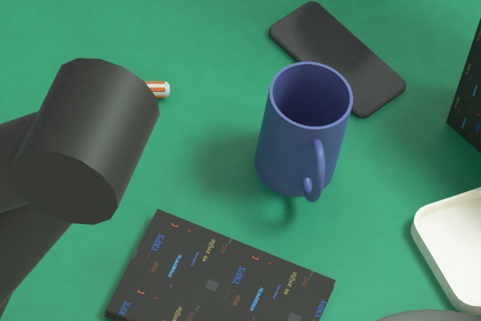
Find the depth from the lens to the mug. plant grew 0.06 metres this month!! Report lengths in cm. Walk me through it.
Physical span: about 13.6 cm
Opposite edges: (284, 194), (320, 63)
Span in the image = sqrt((320 - 284)^2 + (194 - 63)^2) = 136 px
Focal length: about 2240 px
Depth = focal length * physical span / span in the image = 2240 * 13.6 / 136 = 224.0 cm
